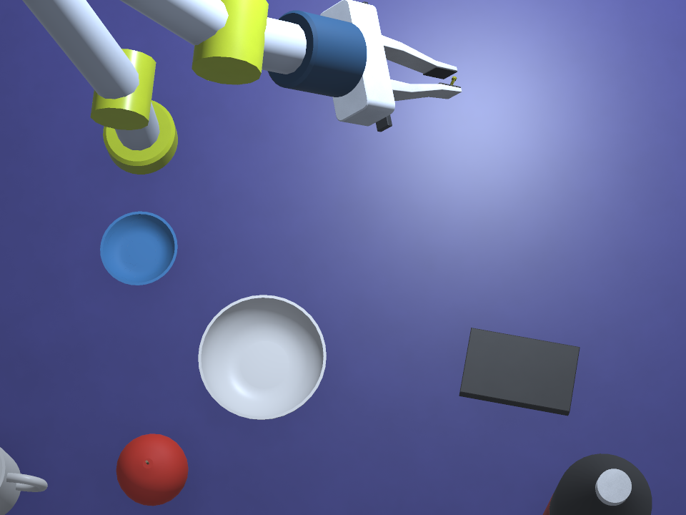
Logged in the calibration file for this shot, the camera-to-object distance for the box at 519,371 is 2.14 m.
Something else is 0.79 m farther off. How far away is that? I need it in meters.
That comes to 2.93 m.

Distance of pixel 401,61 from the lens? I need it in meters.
1.96 m from the camera.

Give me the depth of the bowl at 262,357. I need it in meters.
It's 2.17 m away.

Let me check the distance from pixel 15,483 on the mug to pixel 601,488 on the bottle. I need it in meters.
0.74 m

